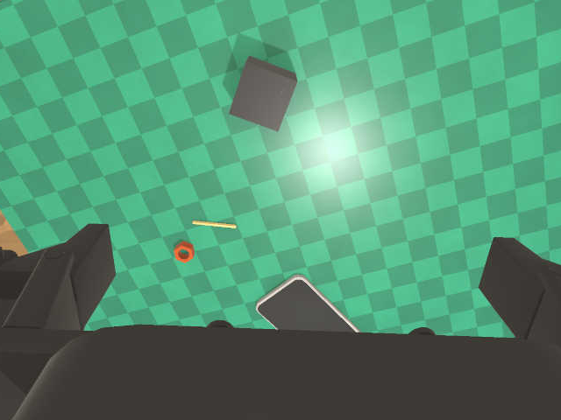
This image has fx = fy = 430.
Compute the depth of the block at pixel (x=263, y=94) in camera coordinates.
Its depth is about 350 millimetres.

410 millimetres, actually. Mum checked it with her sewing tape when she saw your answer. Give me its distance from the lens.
No need to estimate: it's 410 millimetres.

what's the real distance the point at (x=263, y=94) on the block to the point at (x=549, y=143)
323 millimetres

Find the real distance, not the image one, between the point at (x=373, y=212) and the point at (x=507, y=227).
I get 164 millimetres.

